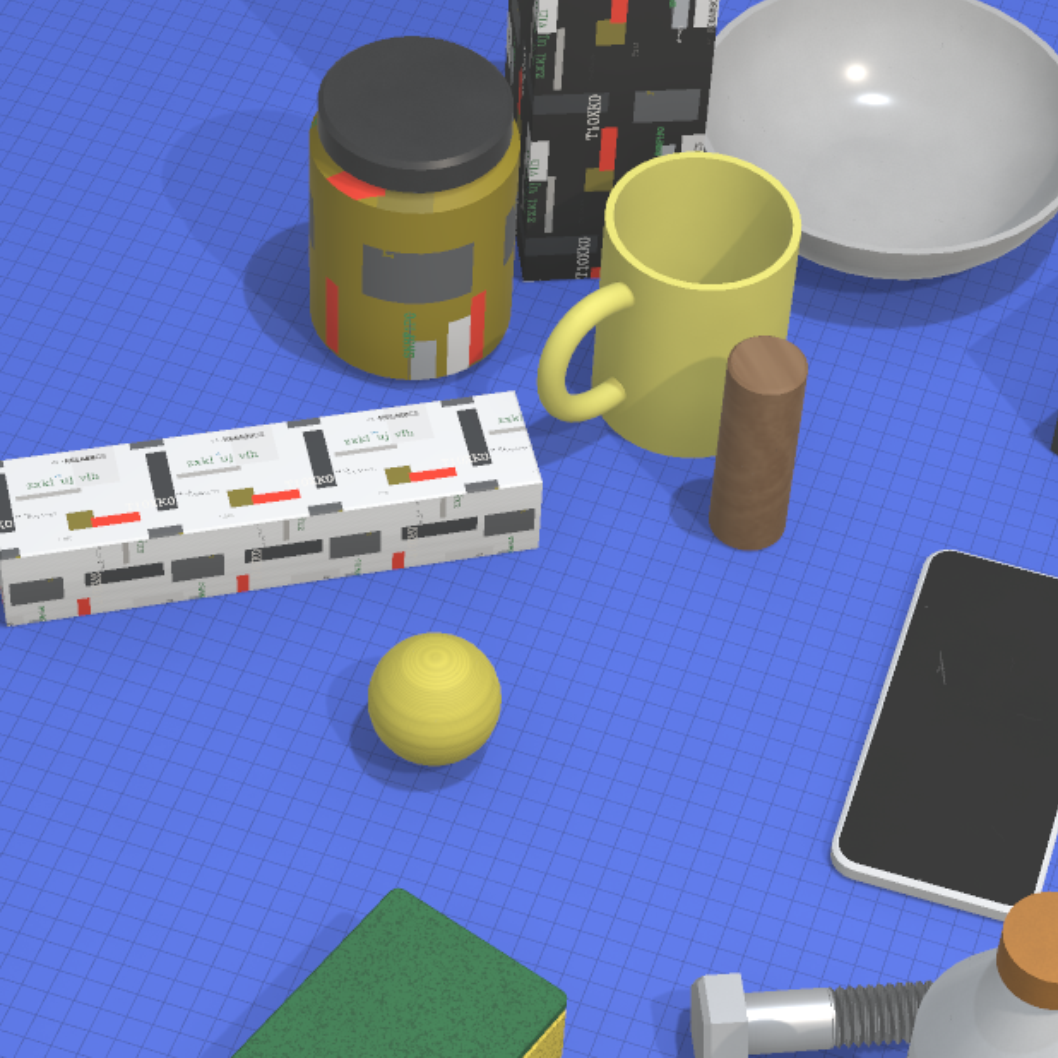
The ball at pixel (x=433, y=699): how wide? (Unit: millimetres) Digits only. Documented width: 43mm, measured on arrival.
43

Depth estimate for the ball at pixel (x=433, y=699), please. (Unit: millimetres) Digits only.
1187

